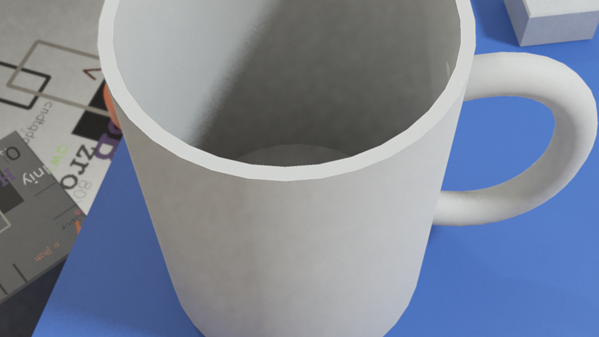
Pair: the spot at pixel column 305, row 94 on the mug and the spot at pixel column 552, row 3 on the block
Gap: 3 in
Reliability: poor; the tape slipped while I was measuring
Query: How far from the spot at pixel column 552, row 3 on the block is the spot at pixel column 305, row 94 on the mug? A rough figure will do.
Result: approximately 4 in
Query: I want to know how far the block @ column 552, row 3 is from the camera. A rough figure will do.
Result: approximately 11 in
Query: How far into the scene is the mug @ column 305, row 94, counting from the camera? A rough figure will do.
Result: approximately 10 in
